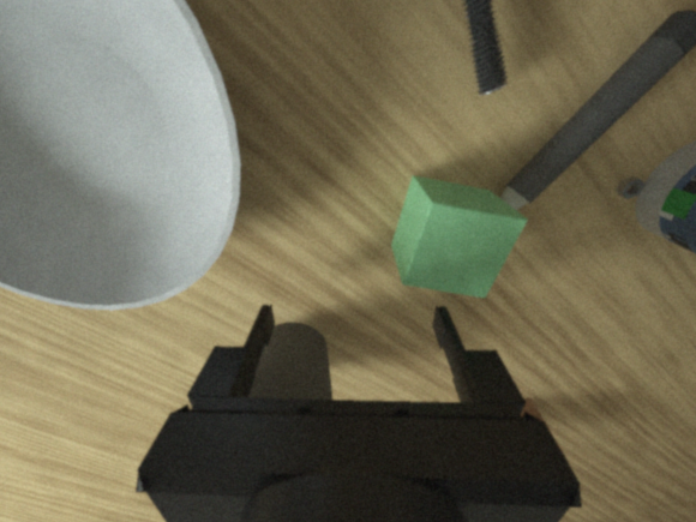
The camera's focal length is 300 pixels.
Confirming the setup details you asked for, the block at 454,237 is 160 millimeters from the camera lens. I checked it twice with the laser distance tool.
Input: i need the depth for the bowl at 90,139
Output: 179 millimeters
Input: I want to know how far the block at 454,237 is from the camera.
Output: 160 millimeters
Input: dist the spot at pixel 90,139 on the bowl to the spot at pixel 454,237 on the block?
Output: 224 millimeters
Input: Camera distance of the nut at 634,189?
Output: 198 millimeters
